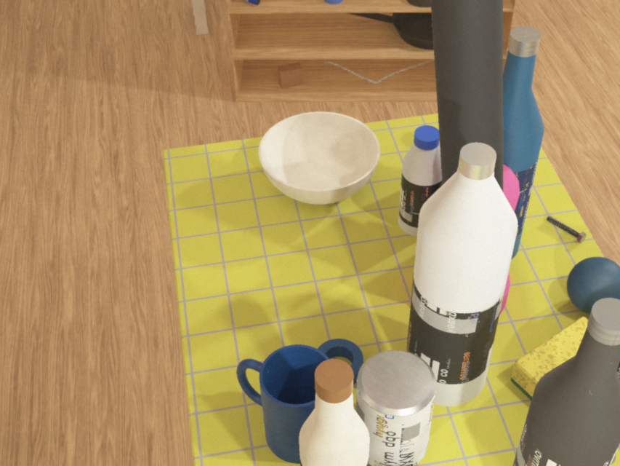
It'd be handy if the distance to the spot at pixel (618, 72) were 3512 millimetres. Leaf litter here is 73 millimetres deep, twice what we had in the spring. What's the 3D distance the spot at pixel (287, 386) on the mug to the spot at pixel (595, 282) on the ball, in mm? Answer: 357 millimetres.
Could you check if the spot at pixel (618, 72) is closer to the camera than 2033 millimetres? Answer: No.
